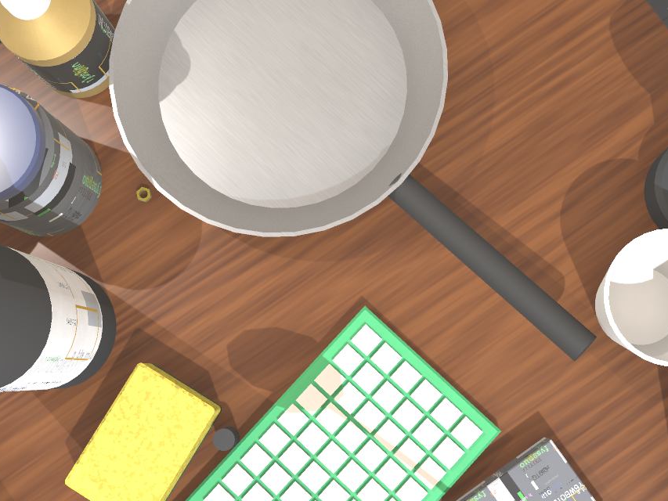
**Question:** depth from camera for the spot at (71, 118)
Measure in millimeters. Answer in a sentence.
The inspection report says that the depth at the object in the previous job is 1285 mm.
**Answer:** The spot at (71, 118) has a depth from the camera of 770 mm.

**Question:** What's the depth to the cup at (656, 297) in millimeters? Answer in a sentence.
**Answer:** Seen from the camera, the cup at (656, 297) lies at a depth of 736 mm.

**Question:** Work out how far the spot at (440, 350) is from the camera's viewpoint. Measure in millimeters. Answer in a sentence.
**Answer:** The distance from the camera to the spot at (440, 350) is 741 mm.

